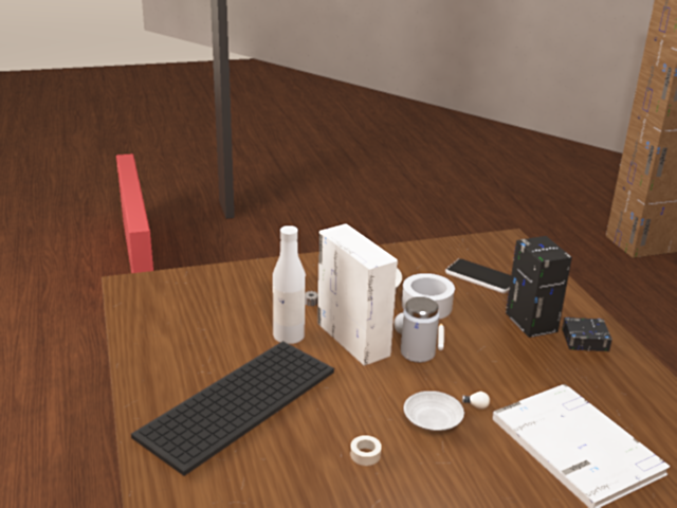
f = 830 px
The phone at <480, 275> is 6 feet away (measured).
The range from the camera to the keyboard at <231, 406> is 5 feet.
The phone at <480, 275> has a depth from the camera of 6 feet.
